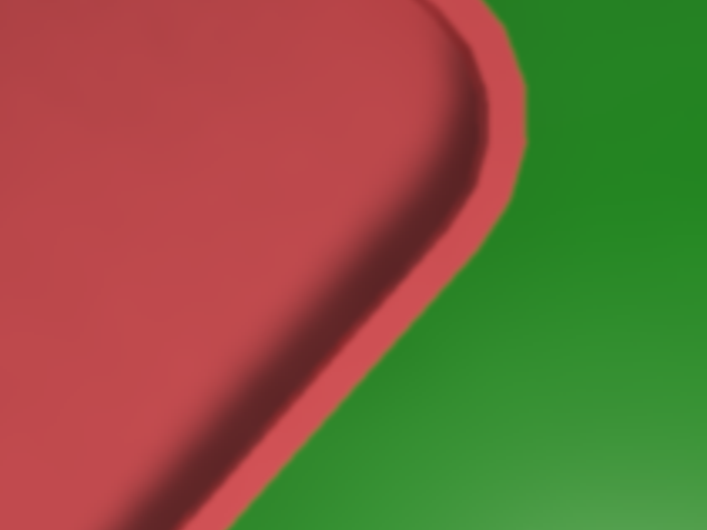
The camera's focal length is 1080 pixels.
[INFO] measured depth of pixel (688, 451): 238 mm
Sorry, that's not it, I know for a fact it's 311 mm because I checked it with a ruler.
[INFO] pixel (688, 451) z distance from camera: 311 mm
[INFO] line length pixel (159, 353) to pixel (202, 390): 16 mm
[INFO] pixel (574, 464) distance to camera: 308 mm
